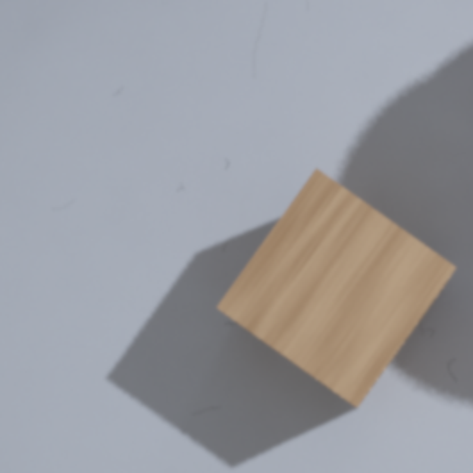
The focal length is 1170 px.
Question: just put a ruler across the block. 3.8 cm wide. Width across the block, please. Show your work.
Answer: Actual span = 3.8 cm (as stated)
Answer: 3.8 cm
